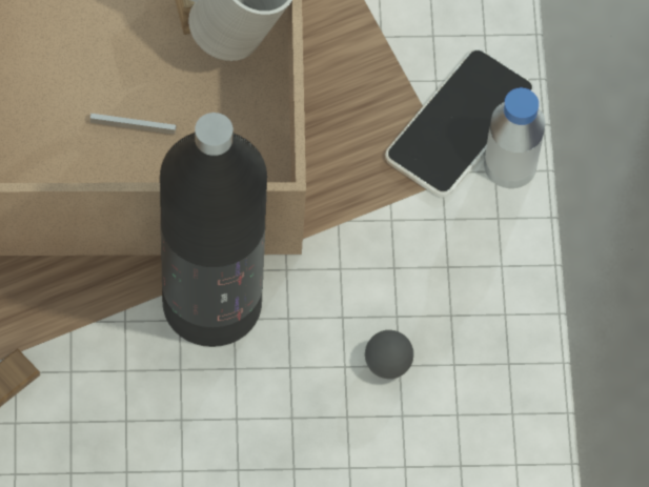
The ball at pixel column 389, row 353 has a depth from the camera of 8.8 feet.
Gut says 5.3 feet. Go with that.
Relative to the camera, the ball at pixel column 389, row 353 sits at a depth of 8.8 feet.
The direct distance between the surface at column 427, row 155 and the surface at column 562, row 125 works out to 2.6 feet.
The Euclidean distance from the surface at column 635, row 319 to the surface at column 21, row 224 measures 3.2 feet.
